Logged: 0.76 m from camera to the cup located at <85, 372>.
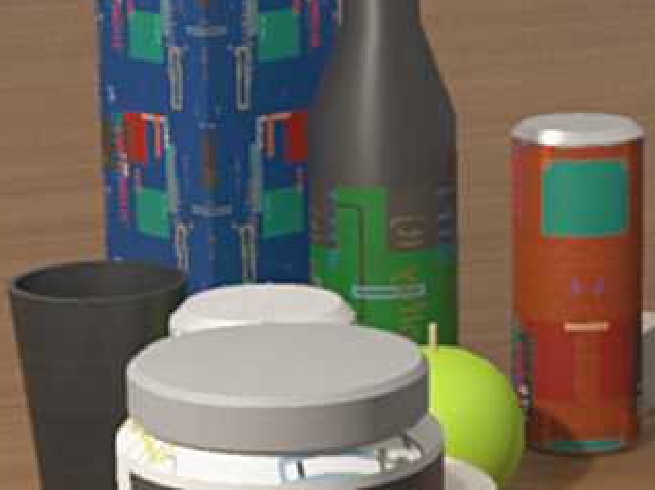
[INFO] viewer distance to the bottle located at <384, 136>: 0.81 m
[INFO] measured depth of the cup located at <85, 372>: 0.76 m
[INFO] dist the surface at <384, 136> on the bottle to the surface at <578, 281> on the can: 0.08 m
